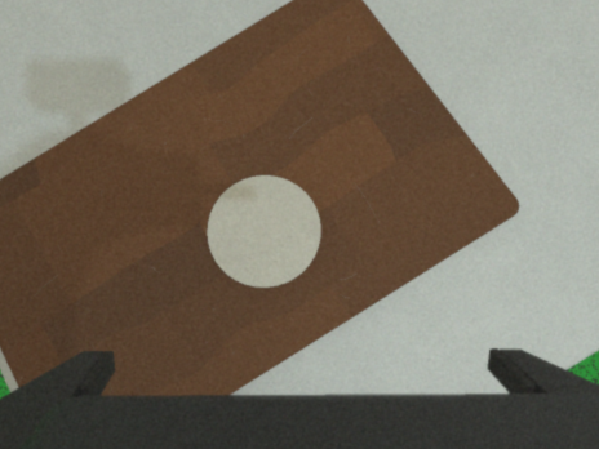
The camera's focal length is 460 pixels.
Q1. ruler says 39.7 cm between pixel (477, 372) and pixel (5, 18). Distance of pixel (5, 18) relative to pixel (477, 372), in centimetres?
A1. 39.7

